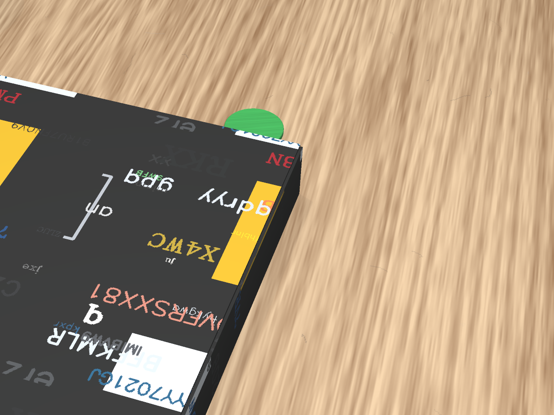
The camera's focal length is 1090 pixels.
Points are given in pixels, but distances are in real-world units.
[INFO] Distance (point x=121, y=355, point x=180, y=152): 8.7 cm
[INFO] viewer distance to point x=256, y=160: 36.5 cm
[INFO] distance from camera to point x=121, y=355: 30.5 cm
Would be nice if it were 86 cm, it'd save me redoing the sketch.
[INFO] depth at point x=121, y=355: 30.5 cm
